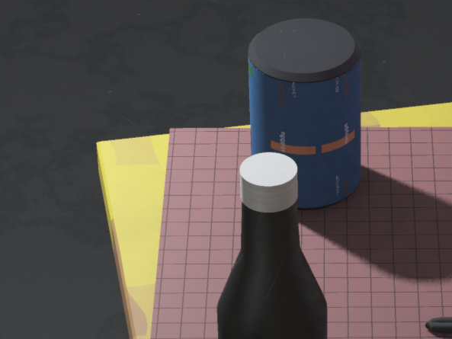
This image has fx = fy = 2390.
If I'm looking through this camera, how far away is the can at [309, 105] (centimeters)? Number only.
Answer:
155
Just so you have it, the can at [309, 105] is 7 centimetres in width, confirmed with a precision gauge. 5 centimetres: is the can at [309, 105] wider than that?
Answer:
Yes.
